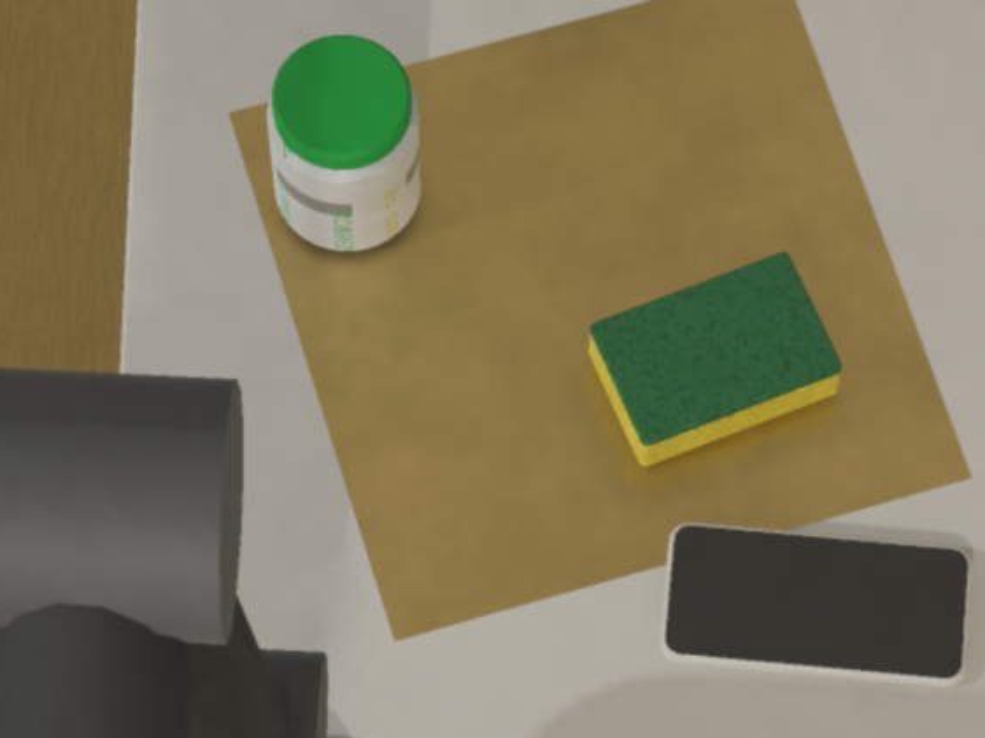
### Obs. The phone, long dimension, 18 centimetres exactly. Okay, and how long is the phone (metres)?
0.18 m.

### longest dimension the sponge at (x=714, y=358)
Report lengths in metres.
0.14 m.

